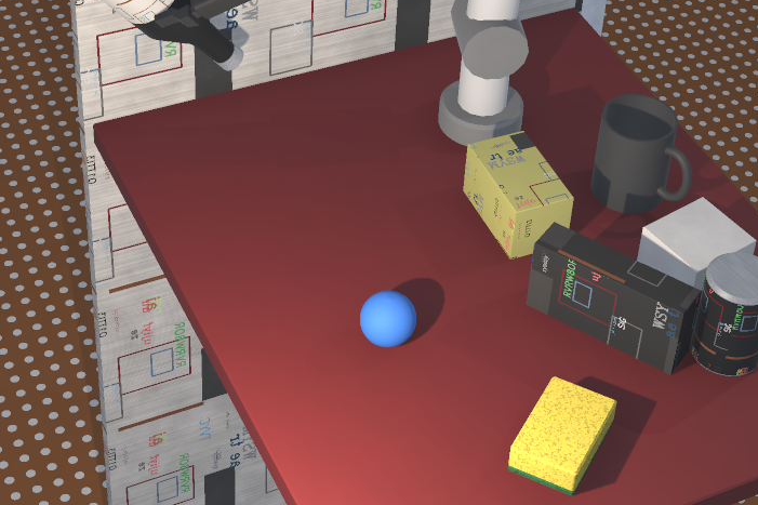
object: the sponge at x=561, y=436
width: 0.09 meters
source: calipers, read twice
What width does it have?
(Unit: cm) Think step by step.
True size = 9.0 cm, as given
No estimate is needed, so the answer is 9.0 cm.
